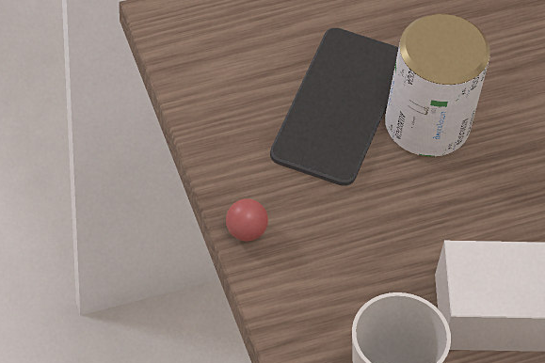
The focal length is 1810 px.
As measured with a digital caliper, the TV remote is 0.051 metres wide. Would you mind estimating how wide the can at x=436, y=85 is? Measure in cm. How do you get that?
Depth ≈ 149.8 cm
Edge pixels: (392, 76), (479, 94)
Apparent size = √((479 - 392)² + (94 - 76)²) = 89 px
Physical size = depth · apparent size / focal length = 149.8 · 89 / 1810 = 7.4 cm
